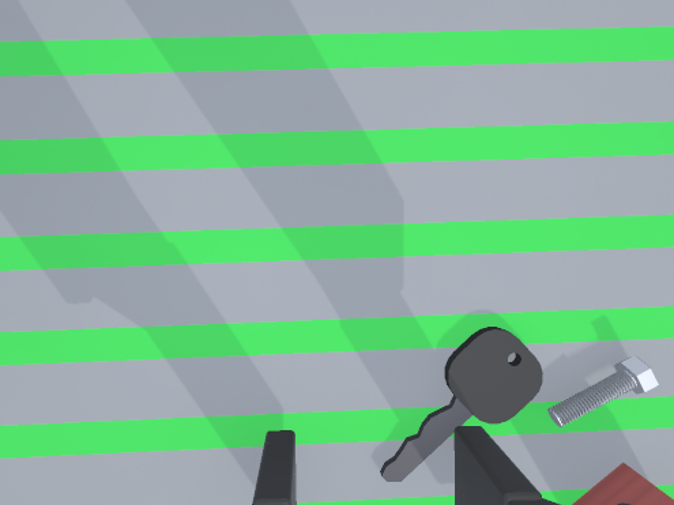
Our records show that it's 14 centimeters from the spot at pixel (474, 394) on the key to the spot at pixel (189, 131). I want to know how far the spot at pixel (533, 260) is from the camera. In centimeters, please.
approximately 17 cm
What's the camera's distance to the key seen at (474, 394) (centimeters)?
approximately 16.7 cm
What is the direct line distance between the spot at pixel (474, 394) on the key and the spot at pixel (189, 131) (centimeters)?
14 cm
